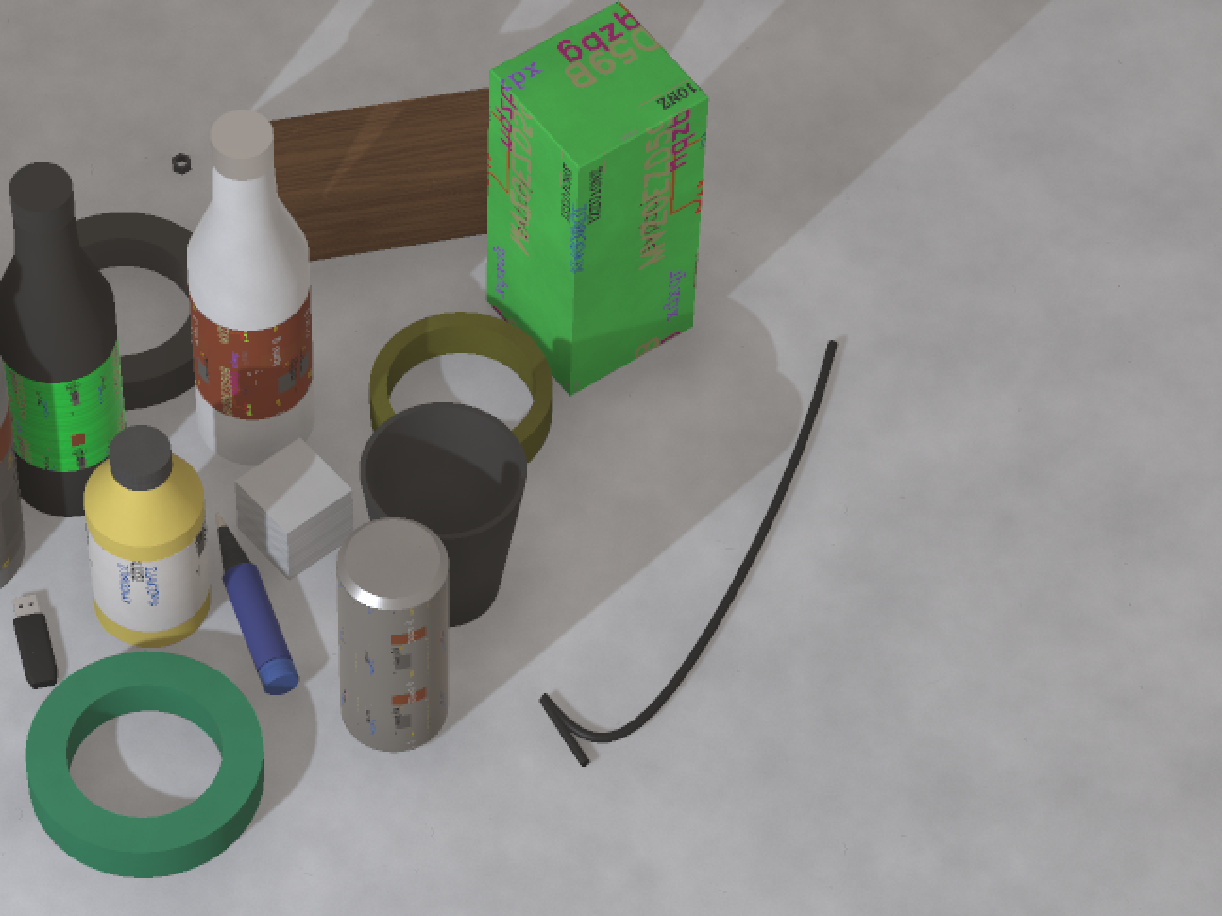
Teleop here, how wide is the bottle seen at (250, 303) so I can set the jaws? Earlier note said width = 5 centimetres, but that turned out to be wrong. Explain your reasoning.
Depth ≈ 247.7 cm
Endpoints: (190, 290), (309, 285)
Span in pixels = √((309 − 190)² + (290 − 285)²) = 119 px
Focal length ≈ 5060 px
Real span = depth × span in pixels ÷ focal length = 247.7 × 119 ÷ 5060 = 5.8 cm
